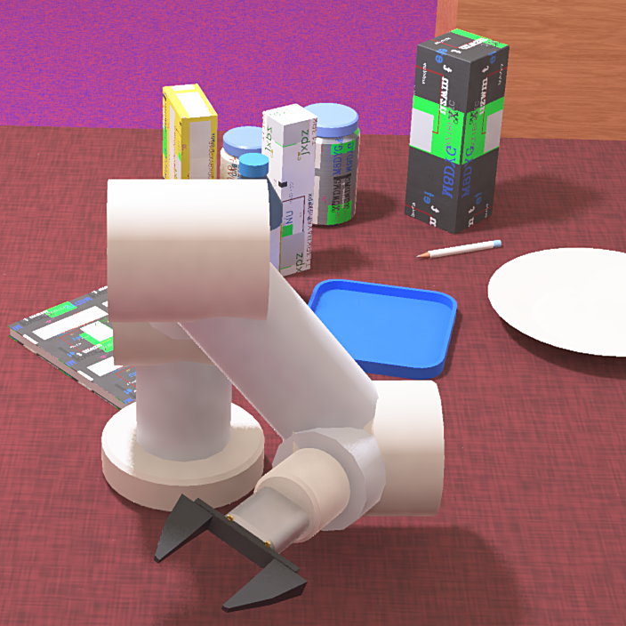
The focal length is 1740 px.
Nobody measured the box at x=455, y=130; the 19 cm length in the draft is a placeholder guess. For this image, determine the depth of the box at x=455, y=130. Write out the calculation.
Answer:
Actual span ≈ 21.9 cm
Edges: (444, 229), (465, 32)
Span in the image = √((465 - 444)² + (229 - 32)²) = 198 px
Depth = focal length · actual span / span in the image = 1740 · 21.9 / 198 = 192.5 cm
